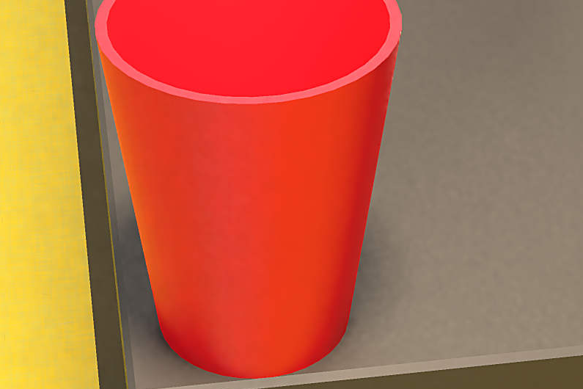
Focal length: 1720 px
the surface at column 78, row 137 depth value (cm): 144.6
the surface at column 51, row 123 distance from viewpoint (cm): 203
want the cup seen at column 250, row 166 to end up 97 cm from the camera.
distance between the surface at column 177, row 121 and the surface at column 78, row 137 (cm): 103.5
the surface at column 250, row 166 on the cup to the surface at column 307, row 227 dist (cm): 2.9
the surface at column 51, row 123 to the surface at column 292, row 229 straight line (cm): 161.3
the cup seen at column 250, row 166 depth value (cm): 42.7
